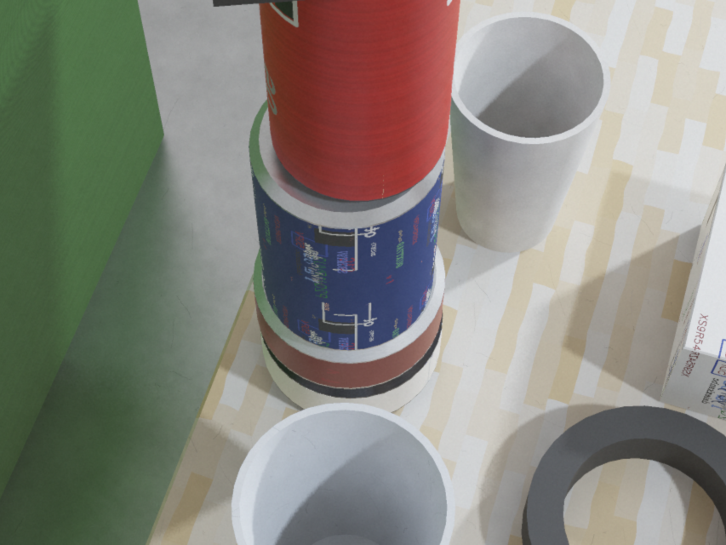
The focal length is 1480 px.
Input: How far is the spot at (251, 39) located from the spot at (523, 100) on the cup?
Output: ~1.046 metres
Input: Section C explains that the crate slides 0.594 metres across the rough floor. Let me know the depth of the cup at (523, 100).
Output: ~0.714 metres
